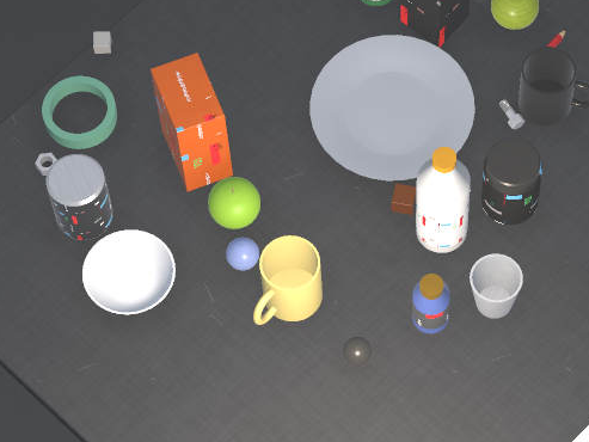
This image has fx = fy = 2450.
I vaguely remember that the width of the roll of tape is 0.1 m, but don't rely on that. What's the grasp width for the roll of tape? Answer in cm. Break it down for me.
Depth ~ 322.9 cm
Edges: (42, 112), (116, 112)
Size in the image = 116 - 42 = 74 px
Real size = depth * size in the image / focal length = 322.9 * 74 / 2450 = 9.8 cm
